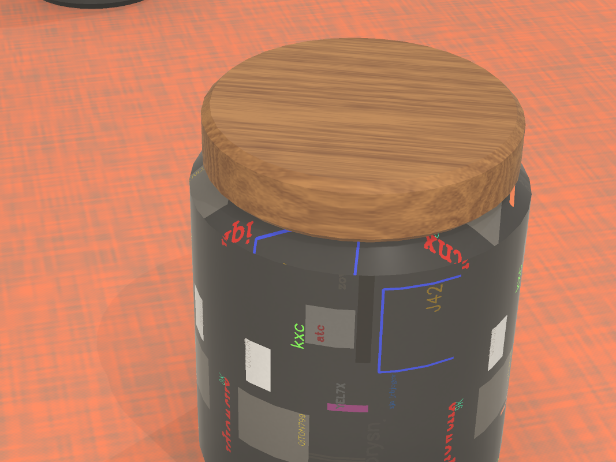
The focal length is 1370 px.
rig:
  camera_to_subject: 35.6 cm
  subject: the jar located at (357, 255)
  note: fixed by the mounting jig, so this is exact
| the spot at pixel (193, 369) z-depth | 48.2 cm |
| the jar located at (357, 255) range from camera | 35.6 cm |
